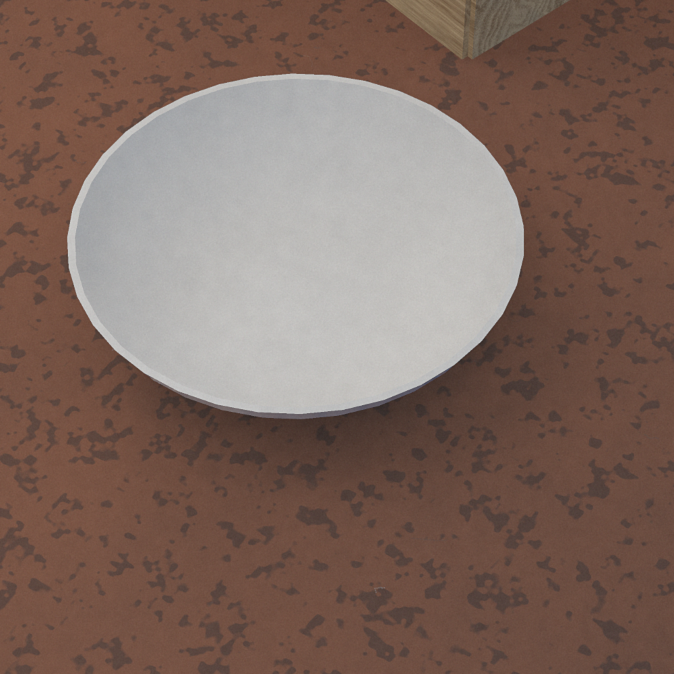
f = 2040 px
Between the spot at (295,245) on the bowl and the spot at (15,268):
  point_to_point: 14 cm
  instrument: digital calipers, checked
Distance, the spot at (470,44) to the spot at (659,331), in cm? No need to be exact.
roughly 21 cm

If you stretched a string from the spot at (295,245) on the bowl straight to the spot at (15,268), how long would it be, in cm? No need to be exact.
14 cm

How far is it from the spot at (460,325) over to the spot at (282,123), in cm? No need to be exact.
roughly 15 cm

